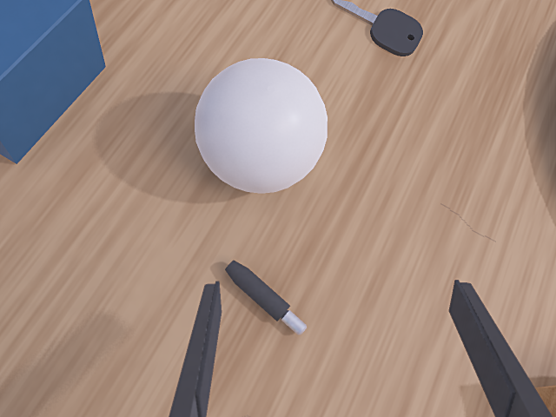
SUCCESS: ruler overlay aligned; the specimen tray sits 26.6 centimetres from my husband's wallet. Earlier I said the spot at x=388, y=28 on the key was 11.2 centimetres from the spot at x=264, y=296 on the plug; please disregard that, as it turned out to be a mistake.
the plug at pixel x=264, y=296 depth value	21.3 centimetres
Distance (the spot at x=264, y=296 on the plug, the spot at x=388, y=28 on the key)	16.9 centimetres
